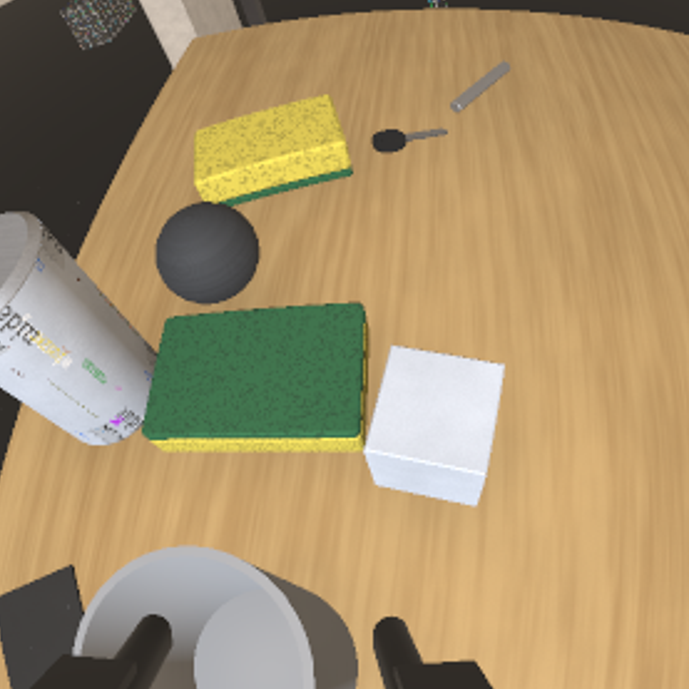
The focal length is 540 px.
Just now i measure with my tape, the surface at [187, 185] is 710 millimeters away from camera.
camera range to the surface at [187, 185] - 710 millimeters
